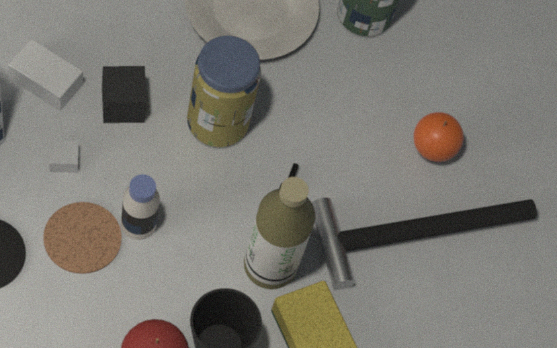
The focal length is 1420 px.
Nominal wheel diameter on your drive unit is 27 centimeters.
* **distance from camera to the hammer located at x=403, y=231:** 171 centimeters
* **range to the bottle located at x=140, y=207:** 162 centimeters
